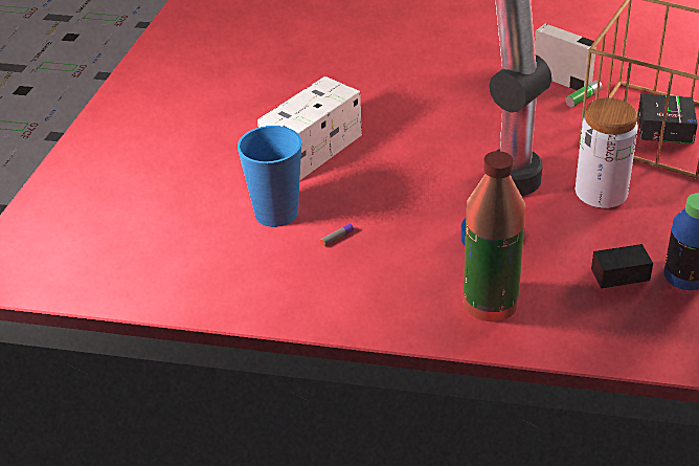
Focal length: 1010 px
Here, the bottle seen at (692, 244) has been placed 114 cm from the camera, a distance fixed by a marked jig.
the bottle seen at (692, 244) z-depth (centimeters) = 114
